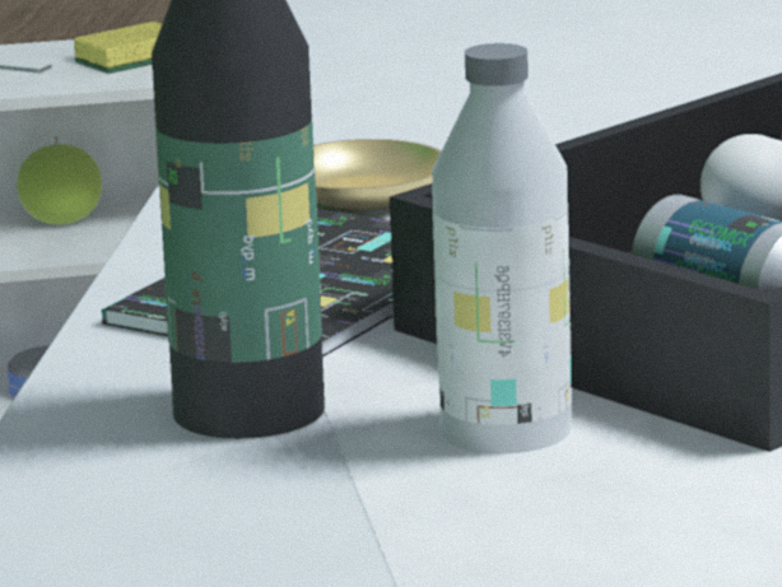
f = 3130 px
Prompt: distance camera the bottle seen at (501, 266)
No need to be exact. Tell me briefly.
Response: Roughly 147 cm.

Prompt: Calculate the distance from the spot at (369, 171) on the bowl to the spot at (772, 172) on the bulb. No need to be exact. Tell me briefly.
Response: ~34 cm

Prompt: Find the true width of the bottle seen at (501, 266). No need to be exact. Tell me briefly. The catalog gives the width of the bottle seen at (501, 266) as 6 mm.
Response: 6 mm can't be right. It looks like about 6 cm.

